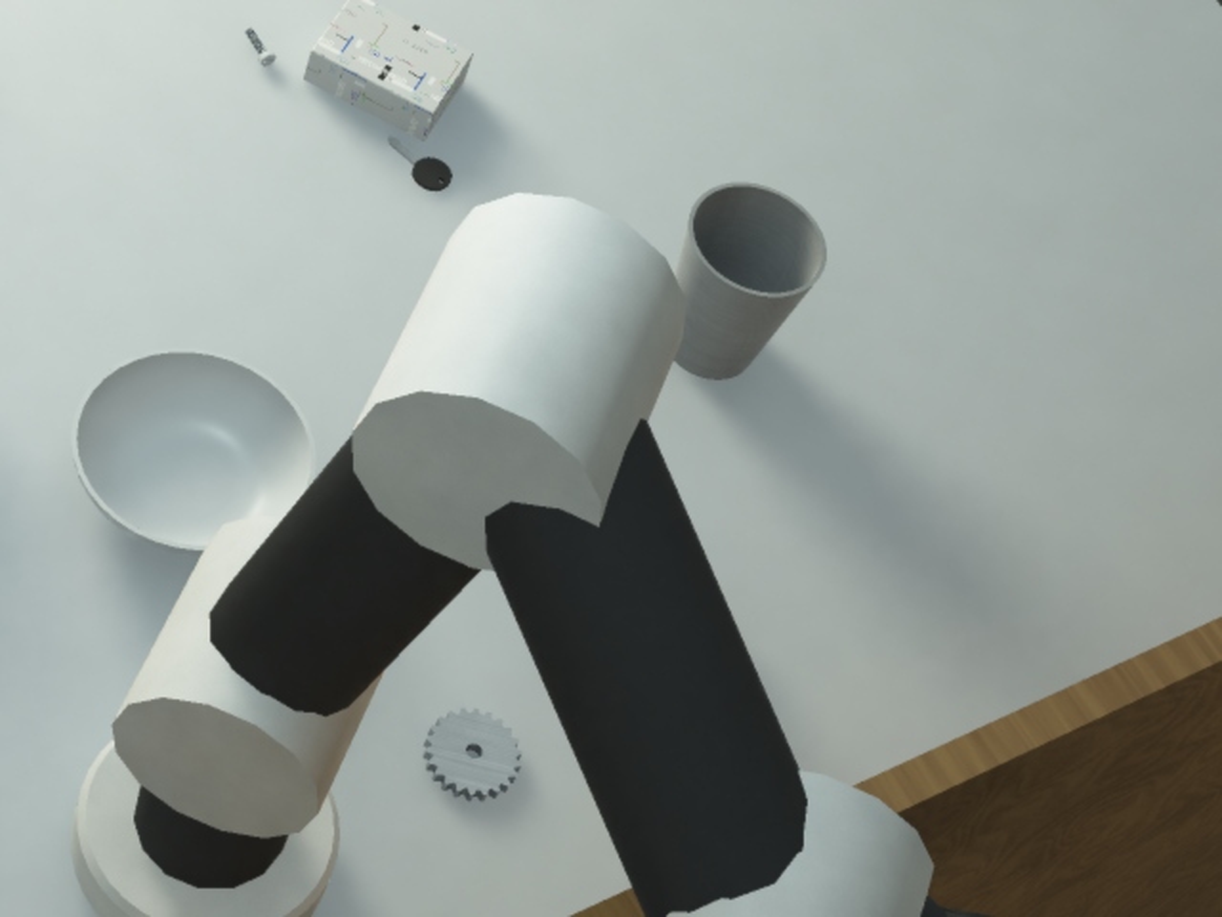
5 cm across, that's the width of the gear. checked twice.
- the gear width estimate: 5 cm
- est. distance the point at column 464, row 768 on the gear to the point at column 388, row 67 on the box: 47 cm
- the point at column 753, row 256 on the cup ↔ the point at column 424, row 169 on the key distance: 21 cm
